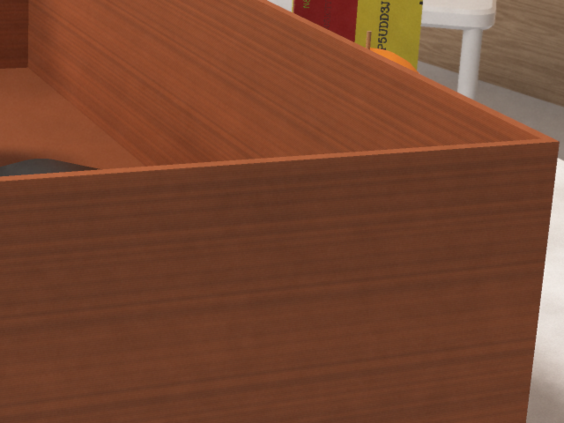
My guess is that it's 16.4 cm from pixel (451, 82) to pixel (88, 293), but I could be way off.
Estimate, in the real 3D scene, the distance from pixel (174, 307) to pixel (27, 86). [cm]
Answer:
56.2
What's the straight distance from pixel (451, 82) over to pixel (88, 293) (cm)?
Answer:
346.2
